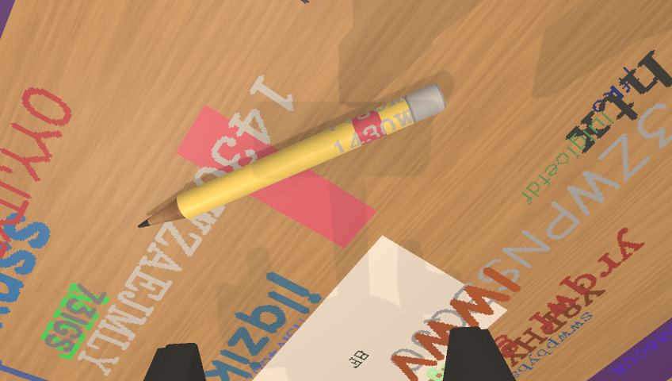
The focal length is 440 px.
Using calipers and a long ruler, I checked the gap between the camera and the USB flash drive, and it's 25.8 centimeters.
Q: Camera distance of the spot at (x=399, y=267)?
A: Approx. 21.3 centimeters
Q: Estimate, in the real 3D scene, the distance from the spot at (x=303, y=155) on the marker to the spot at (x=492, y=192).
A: Approx. 8.8 centimeters
